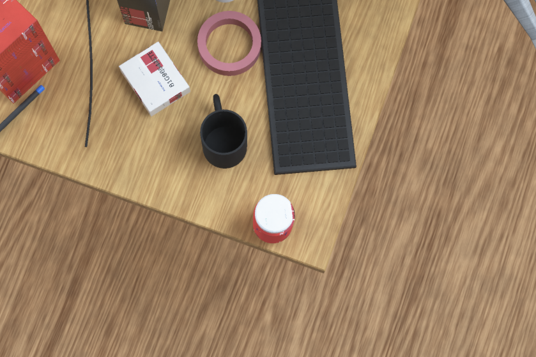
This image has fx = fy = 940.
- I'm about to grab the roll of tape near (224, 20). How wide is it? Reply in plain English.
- Probably around 0.1 m.
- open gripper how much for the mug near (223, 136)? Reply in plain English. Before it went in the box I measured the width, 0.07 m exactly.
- It's 0.07 m, as stated.
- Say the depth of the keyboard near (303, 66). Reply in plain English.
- 1.42 m from the camera.
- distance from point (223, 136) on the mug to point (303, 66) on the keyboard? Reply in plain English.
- 0.16 m
